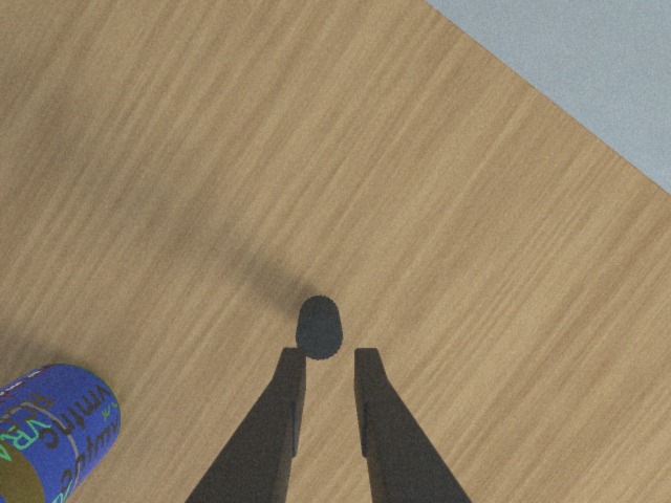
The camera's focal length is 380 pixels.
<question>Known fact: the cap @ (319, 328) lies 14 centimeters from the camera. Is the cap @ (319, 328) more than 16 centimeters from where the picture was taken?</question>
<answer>No.</answer>
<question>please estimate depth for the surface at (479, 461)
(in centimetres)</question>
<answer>18.2</answer>
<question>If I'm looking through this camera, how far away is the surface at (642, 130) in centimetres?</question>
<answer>45.5</answer>
